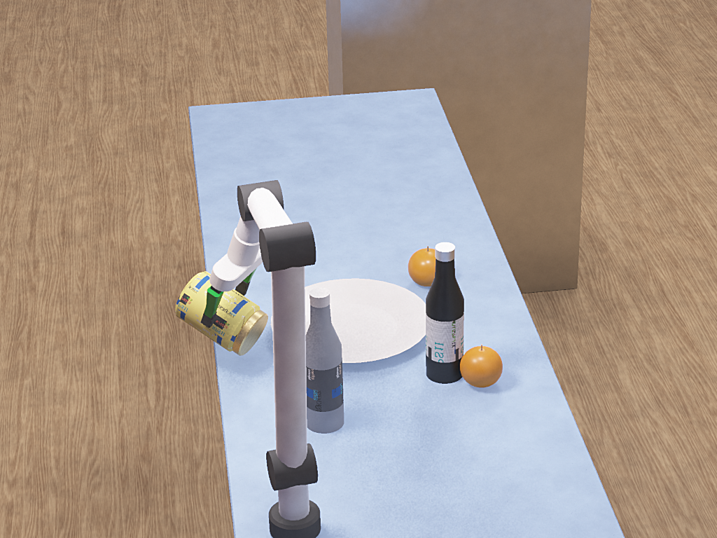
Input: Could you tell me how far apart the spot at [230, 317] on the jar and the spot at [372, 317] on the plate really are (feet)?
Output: around 1 foot
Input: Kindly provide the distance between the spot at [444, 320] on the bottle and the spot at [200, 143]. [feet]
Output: around 3.3 feet
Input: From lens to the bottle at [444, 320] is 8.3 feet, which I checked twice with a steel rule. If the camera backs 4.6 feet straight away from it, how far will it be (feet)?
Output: 12.9 feet
